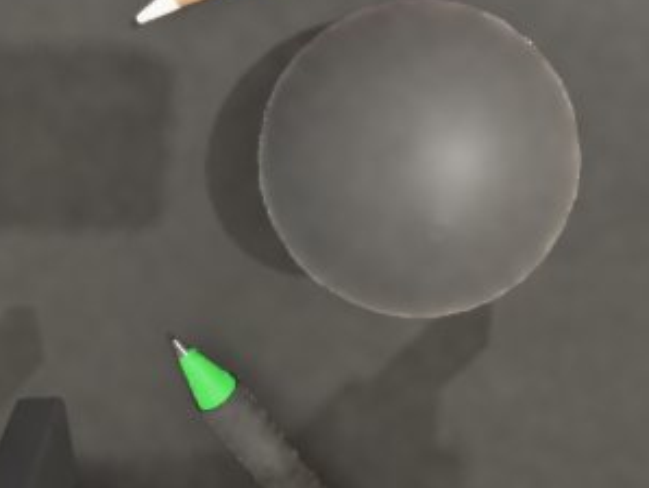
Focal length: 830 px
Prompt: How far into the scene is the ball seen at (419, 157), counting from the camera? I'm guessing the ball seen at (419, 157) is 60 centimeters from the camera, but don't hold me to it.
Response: 8.6 centimeters

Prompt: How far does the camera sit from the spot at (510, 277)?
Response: 9.6 centimeters

